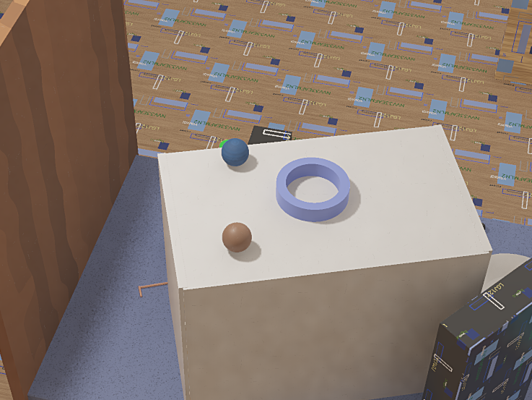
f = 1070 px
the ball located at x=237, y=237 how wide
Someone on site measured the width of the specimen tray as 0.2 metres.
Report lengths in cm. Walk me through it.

Distance from the camera ≈ 140.2 cm
Edge pixels: (221, 237), (251, 237)
Size in the image = 251 - 221 = 30 px
Real size = distance from the camera * size in the image / focal length = 140.2 * 30 / 1070 = 3.9 cm
